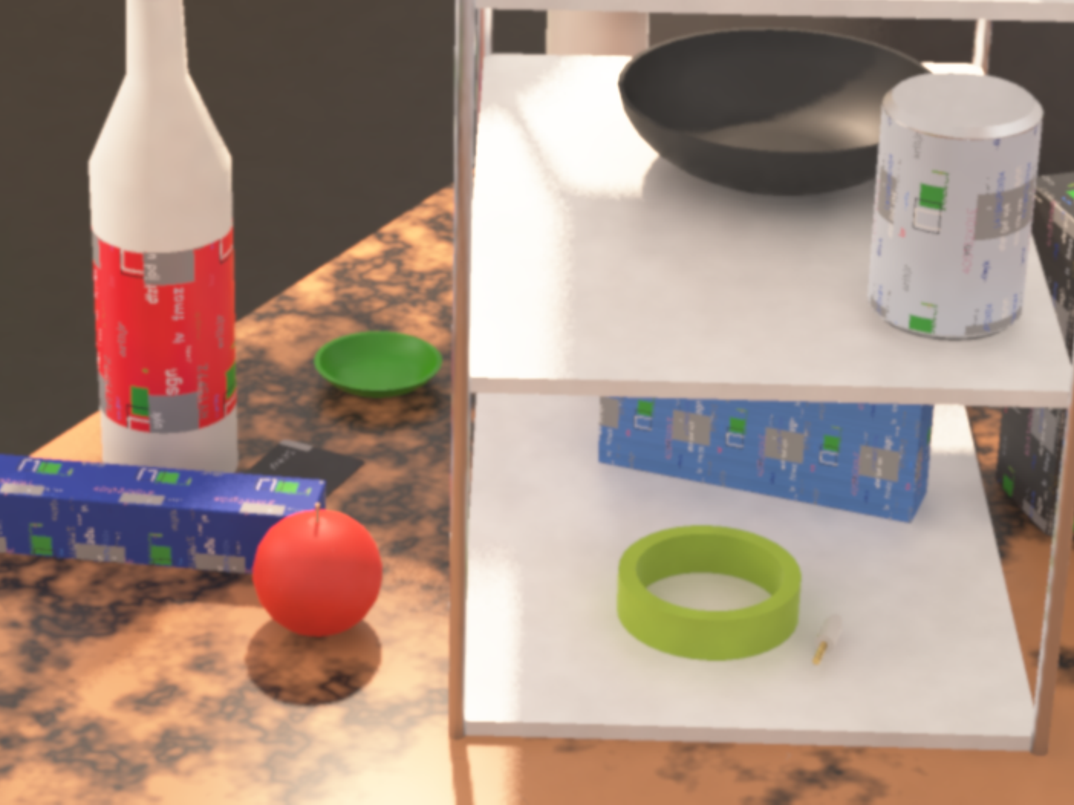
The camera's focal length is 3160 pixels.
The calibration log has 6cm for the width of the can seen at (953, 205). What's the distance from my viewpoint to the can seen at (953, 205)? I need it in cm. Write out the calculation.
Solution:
True size = 6.0 cm (from the question)
Opposite edges: (876, 200), (1032, 212)
Size in pixels = sqrt((1032 - 876)^2 + (212 - 200)^2) = 156 px
Depth = focal length * true size / size in pixels = 3160 * 6.0 / 156 = 121.5 cm
